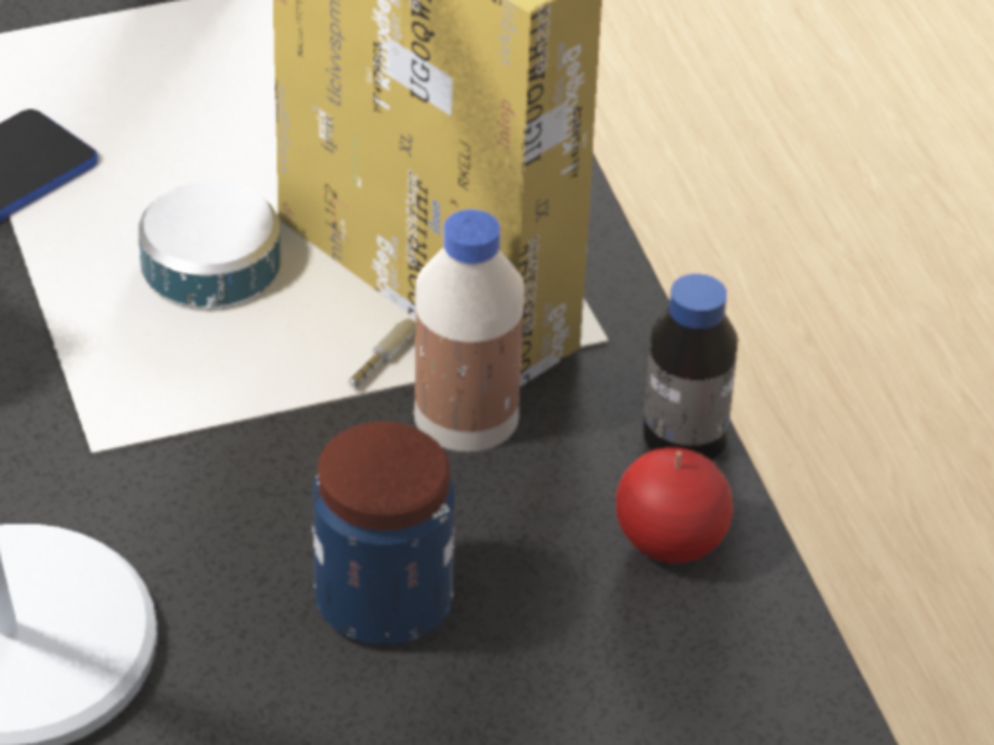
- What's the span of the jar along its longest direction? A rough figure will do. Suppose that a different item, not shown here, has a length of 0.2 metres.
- The true length of the jar, not its pixel size, is 0.1 metres.
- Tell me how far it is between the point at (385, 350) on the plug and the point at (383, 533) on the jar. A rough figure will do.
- The Euclidean distance from the point at (385, 350) on the plug to the point at (383, 533) on the jar measures 0.2 metres.
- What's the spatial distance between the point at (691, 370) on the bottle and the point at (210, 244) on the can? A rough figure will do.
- The segment joining the point at (691, 370) on the bottle and the point at (210, 244) on the can has a length of 0.3 metres.
